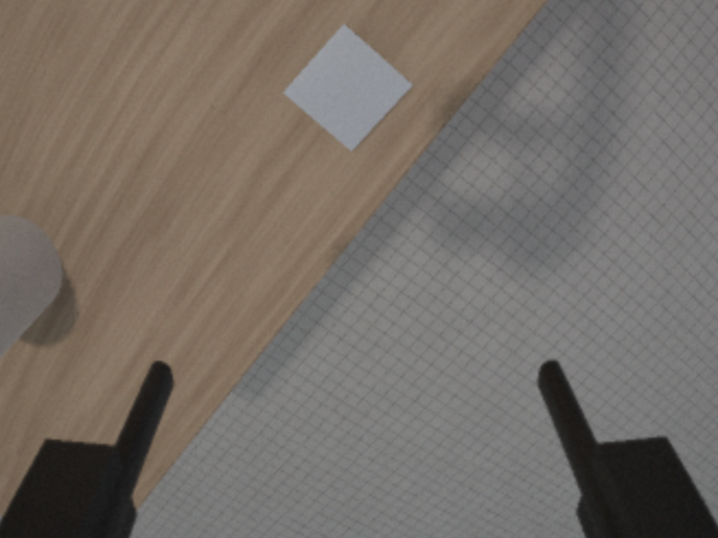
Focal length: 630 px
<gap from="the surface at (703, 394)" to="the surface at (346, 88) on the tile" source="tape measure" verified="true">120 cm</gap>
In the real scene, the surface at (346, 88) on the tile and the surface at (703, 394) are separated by 120 cm, point to point.
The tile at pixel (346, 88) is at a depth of 28 cm.
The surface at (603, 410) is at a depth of 117 cm.
